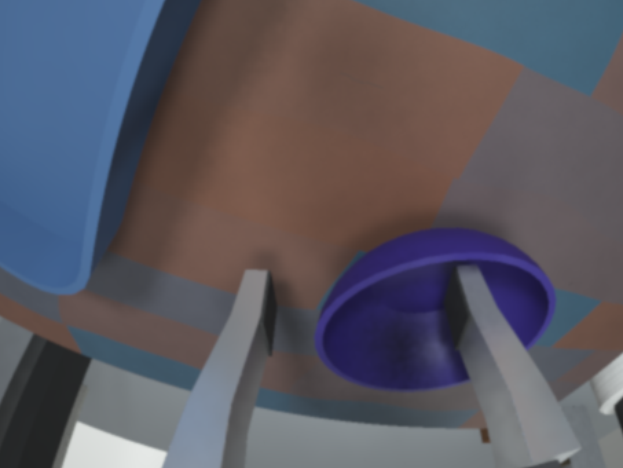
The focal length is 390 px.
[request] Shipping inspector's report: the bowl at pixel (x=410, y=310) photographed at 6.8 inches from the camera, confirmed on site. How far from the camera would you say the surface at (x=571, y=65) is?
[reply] 3.8 inches
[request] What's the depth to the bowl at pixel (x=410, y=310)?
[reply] 6.8 inches
